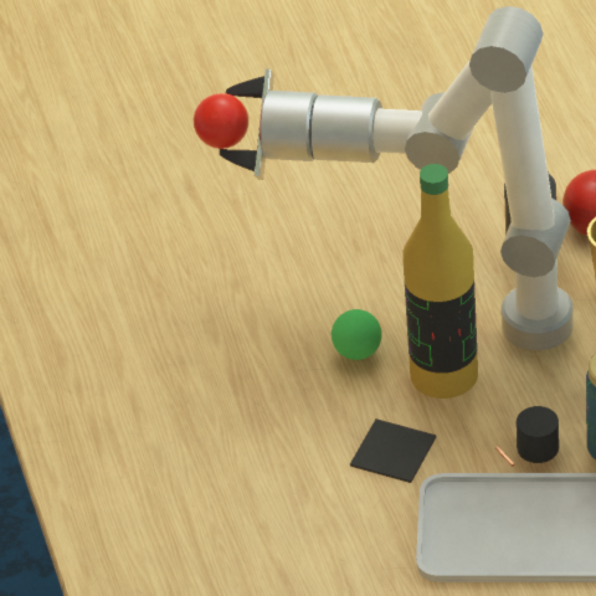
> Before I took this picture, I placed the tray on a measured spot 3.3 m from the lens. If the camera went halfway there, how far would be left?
1.65 m
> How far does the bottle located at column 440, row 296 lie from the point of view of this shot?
3.33 m
